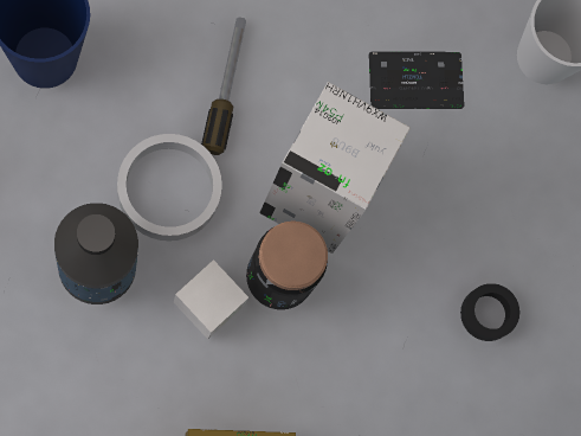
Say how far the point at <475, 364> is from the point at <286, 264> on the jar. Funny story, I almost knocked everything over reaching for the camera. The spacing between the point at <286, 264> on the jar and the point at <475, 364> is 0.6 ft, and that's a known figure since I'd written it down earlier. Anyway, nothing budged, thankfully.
0.6 ft
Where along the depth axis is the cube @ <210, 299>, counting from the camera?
About 3.6 ft
